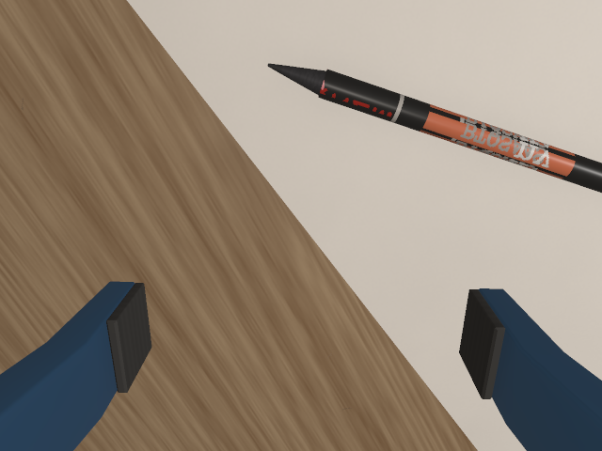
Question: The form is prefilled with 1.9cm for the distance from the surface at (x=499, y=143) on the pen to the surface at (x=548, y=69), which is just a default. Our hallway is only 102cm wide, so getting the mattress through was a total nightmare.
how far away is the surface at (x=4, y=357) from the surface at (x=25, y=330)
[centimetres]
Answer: 1.5cm.

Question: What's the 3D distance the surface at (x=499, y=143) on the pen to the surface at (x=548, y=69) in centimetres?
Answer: 2.5cm.

